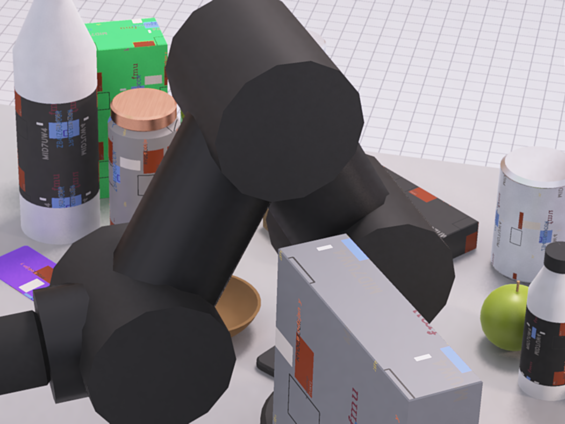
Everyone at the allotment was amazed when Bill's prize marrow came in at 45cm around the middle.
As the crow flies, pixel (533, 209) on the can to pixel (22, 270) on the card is 47.1cm.
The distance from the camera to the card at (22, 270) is 174.3cm.
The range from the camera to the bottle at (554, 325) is 155.5cm.
